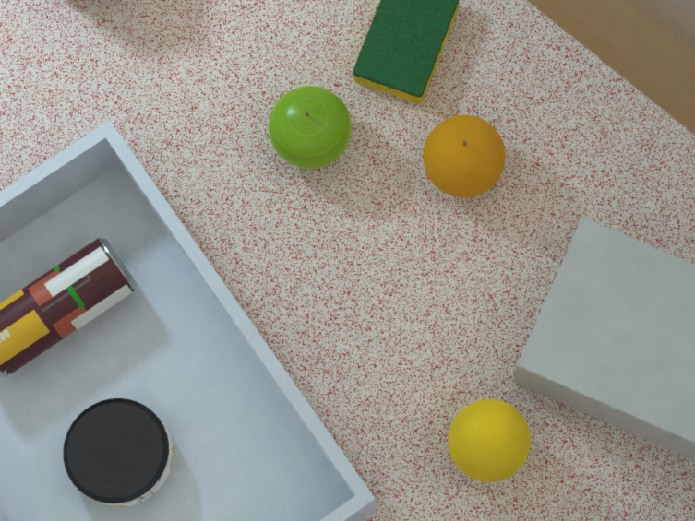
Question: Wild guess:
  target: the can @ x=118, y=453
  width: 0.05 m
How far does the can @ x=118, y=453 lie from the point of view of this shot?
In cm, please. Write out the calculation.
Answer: Actual size ≈ 8.8 cm
Edge pixels: (79, 414), (156, 491)
Size in pixels = √((156 - 79)² + (491 - 414)²) = 109 px
Focal length ≈ 1790 px
Depth = focal length · actual size / size in pixels = 1790 · 8.8 / 109 = 144.5 cm
